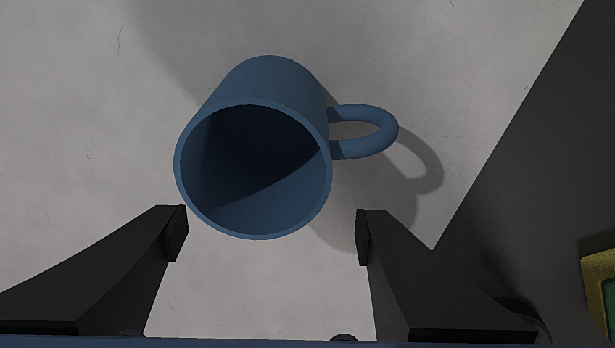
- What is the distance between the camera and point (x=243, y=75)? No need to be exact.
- approx. 21 cm
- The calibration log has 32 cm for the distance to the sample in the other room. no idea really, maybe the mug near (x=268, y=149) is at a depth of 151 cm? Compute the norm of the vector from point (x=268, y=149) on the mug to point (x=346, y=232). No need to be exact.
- approx. 9 cm
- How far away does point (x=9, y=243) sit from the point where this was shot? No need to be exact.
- approx. 32 cm
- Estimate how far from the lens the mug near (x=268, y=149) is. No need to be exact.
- approx. 28 cm
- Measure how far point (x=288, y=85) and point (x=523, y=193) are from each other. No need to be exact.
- approx. 20 cm
